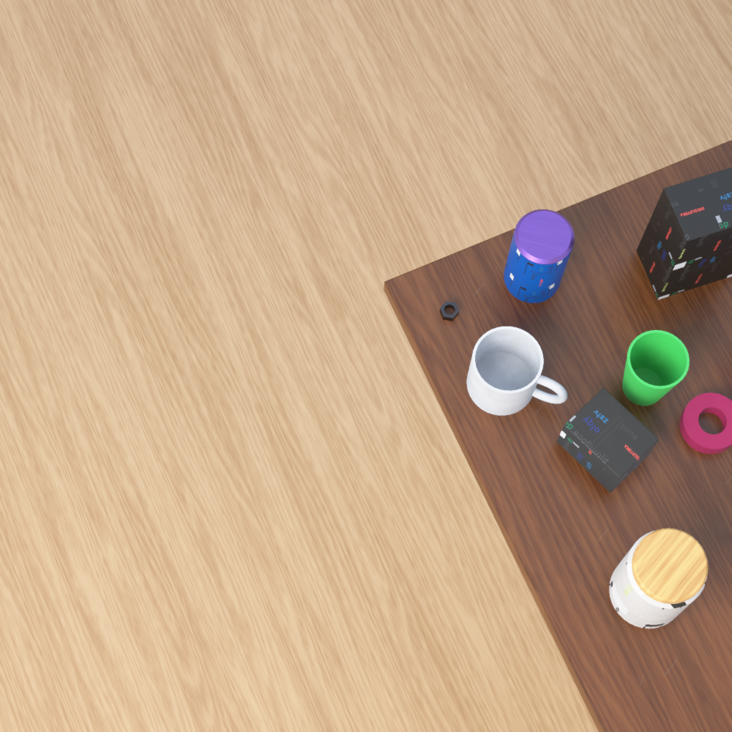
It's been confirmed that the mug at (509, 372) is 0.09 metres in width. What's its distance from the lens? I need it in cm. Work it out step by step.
True size = 9.0 cm, as given
Edges: (467, 379), (542, 362)
Size in pixels = √((542 - 467)² + (379 - 362)²) = 77 px
Focal length ≈ 1590 px
Distance = focal length · true size / size in pixels = 1590 · 9.0 / 77 = 185.8 cm
